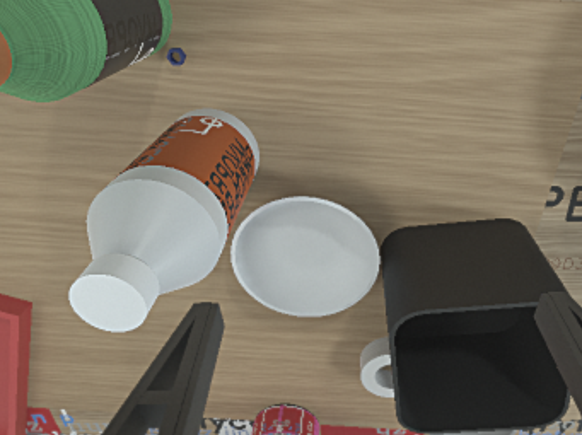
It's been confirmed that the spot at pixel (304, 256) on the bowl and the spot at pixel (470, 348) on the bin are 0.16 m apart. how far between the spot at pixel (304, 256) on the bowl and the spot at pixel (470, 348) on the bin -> 0.16 m
